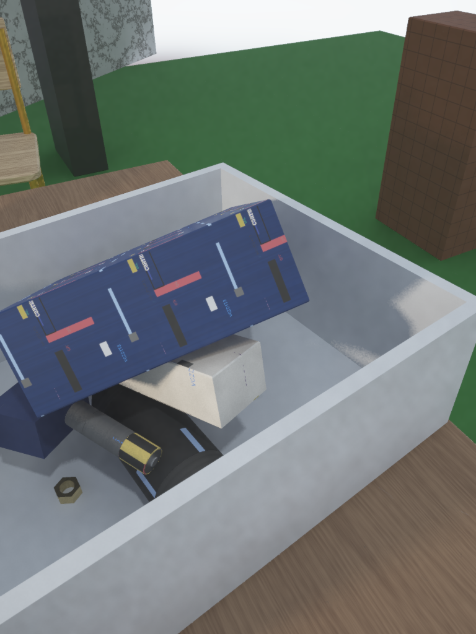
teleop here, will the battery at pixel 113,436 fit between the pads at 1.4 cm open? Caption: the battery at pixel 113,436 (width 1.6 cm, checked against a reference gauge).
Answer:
No
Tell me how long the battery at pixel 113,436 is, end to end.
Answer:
6 cm
